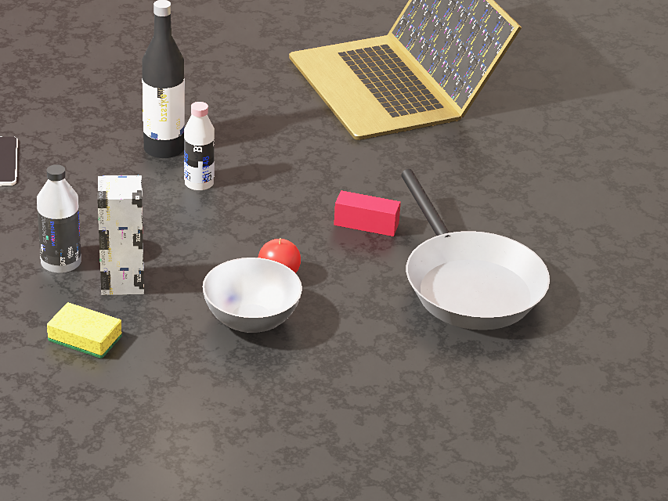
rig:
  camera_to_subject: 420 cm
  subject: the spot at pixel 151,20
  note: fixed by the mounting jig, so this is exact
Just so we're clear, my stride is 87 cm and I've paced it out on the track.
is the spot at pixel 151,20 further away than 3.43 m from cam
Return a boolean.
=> True
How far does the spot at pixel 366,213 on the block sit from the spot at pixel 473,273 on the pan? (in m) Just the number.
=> 0.25
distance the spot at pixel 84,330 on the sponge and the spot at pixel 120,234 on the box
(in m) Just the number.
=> 0.2
